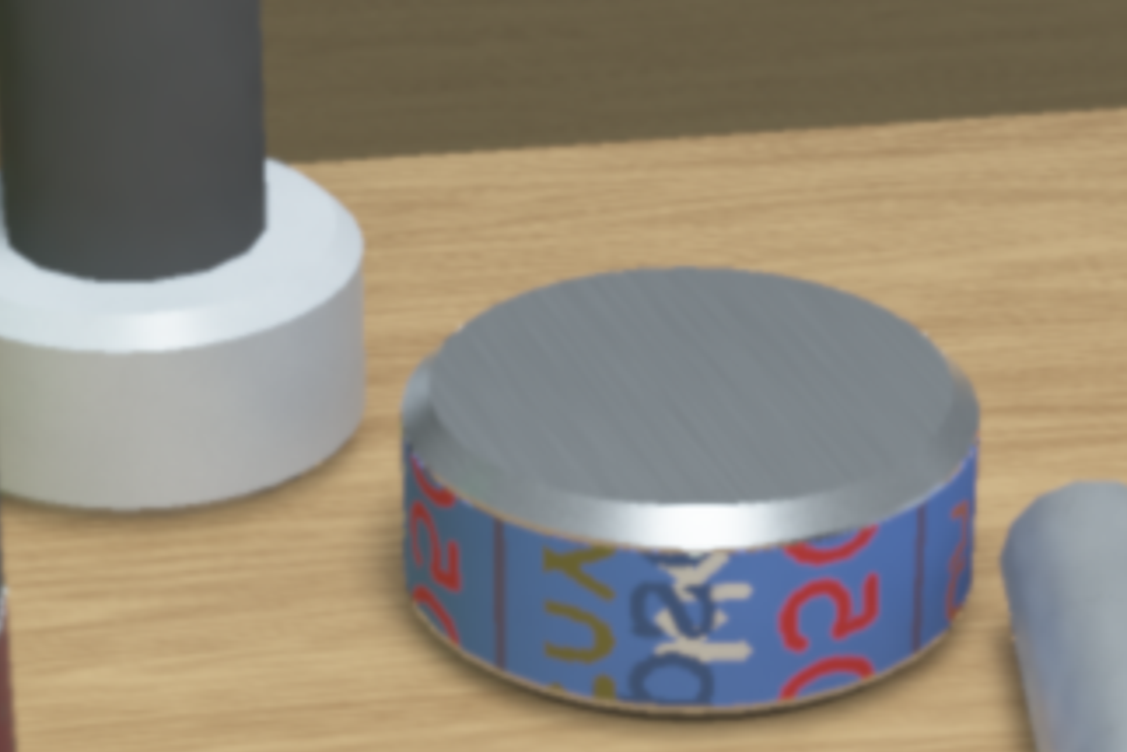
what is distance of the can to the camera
66 cm.
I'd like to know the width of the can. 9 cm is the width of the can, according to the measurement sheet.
9 cm.
